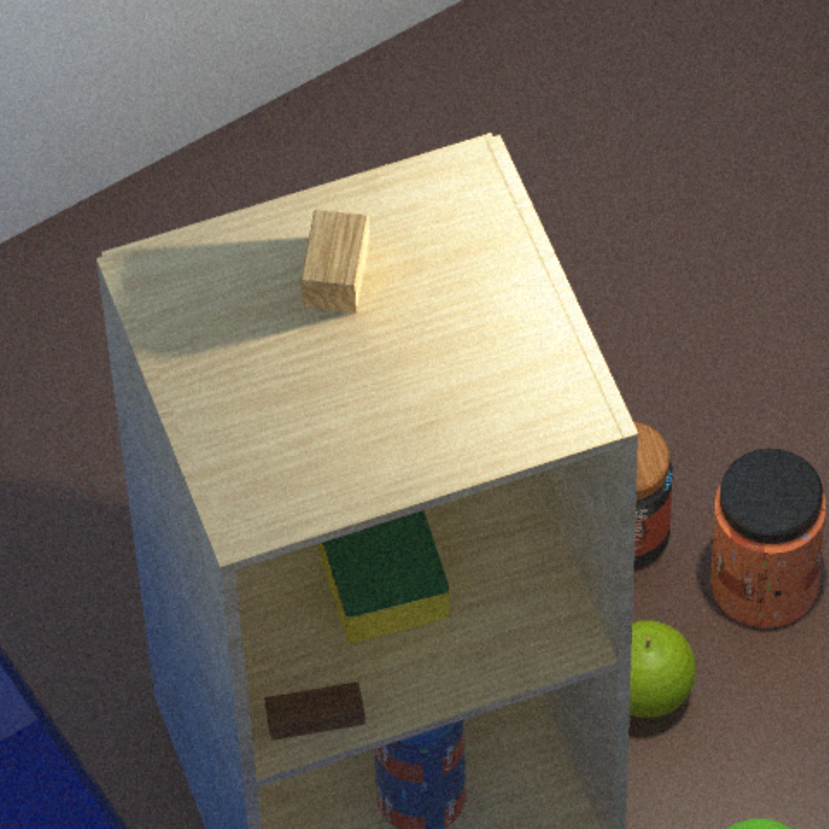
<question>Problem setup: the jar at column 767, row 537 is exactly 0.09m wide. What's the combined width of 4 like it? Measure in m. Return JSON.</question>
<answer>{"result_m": 0.36}</answer>
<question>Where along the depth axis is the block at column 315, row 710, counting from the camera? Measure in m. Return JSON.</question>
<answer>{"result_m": 3.69}</answer>
